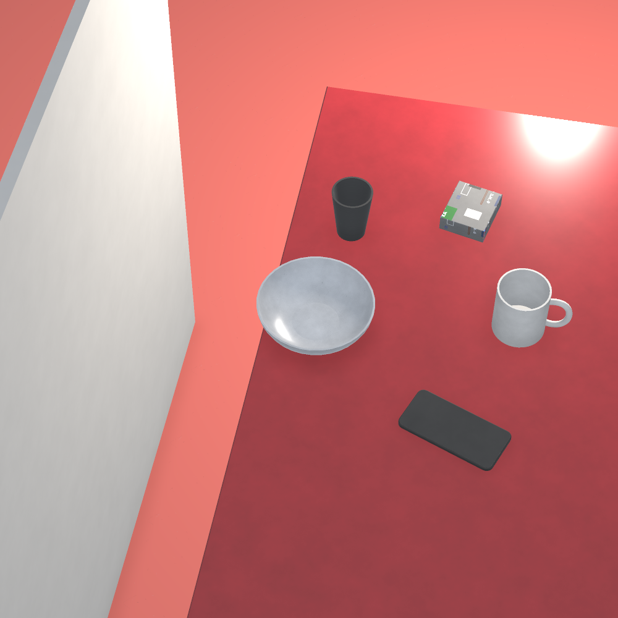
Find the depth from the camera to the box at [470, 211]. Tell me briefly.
About 2.62m.
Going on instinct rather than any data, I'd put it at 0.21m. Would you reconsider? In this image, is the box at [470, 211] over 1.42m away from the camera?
Yep
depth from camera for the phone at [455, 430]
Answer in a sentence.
I'd say 2.39m.
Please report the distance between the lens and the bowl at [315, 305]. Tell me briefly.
Depth: 2.53m.
